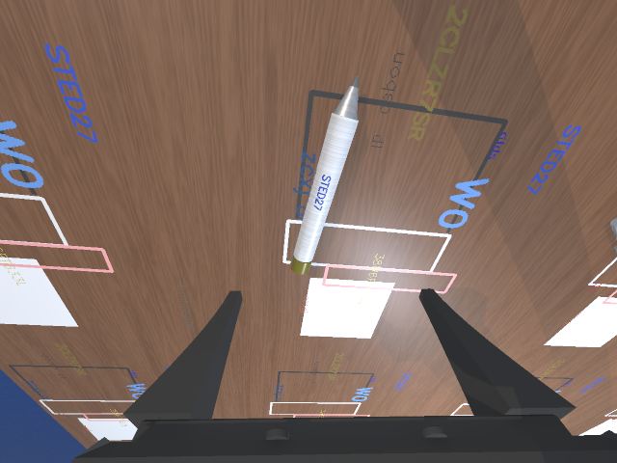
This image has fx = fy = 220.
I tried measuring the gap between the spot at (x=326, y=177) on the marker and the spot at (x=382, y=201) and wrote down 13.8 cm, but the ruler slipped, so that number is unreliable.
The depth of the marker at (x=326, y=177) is 15.3 cm.
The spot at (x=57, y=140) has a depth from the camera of 15 cm.
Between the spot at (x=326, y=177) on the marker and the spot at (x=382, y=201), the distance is 5.8 cm.
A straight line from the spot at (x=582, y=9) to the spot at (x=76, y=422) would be 72.9 cm long.
